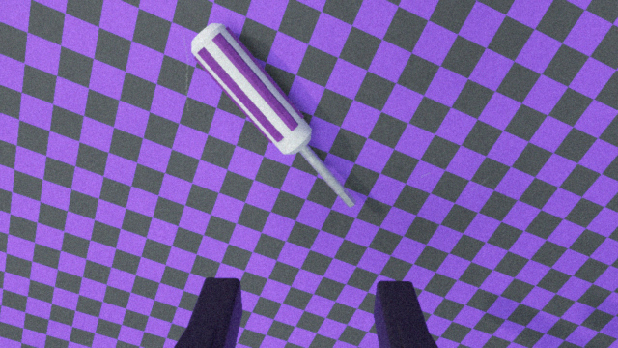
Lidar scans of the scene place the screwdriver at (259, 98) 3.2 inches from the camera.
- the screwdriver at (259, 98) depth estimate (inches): 3.2
